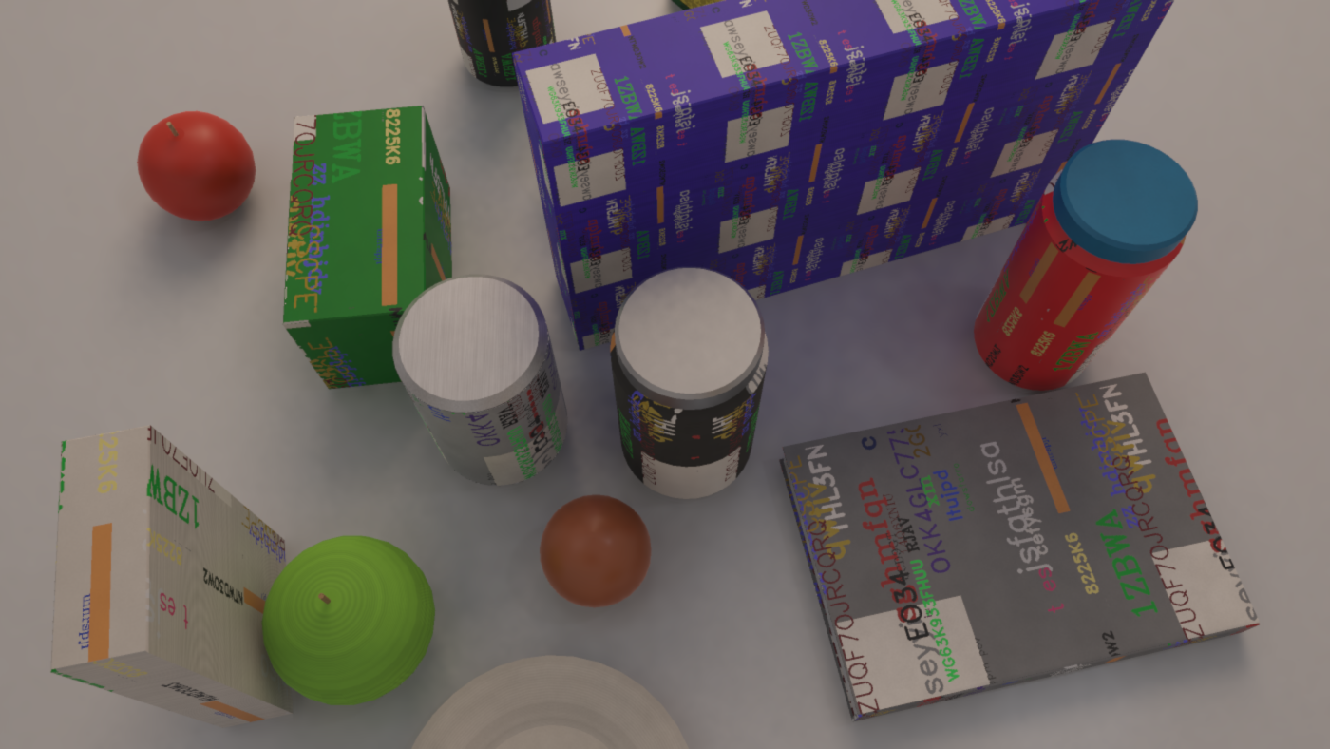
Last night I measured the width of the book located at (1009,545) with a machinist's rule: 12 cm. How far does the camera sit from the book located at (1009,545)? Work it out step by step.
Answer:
True size ~ 12.0 cm (as stated)
Edge pixels: (988, 404), (1050, 676)
Size in the image = sqrt((1050 - 988)**2 + (676 - 404)**2) = 279 px
Focal length ~ 1050 px
Depth = focal length * true size / size in the image = 1050 * 12.0 / 279 = 45.2 cm
